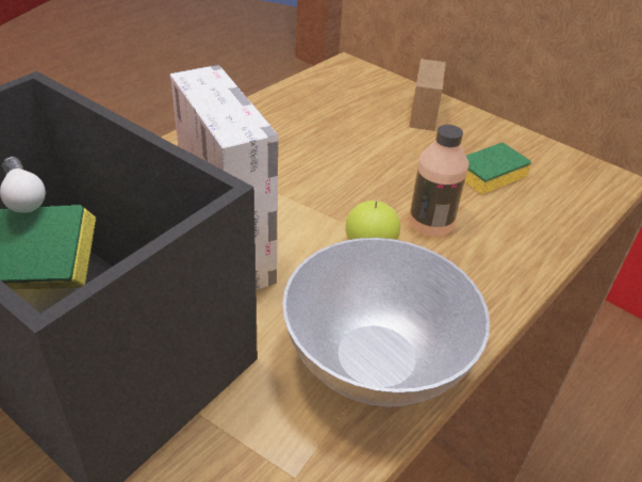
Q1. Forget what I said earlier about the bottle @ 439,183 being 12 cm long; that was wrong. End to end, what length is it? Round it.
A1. 14 cm

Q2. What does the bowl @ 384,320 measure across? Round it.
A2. 19 cm

